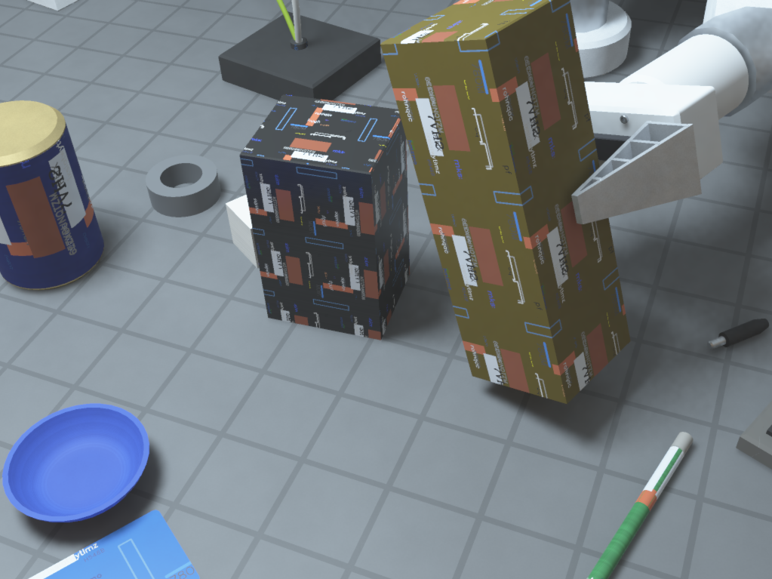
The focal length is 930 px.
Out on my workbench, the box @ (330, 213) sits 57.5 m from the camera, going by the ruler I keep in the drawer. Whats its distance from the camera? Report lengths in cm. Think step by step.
57.5 m can't be right, so I'll go by the picture.
Real size ≈ 14.4 cm
Opposite edges: (321, 99), (328, 329)
Apparent size = √((328 - 321)² + (329 - 99)²) = 230 px
Distance = focal length × real size / apparent size = 930 × 14.4 / 230 = 58.2 cm
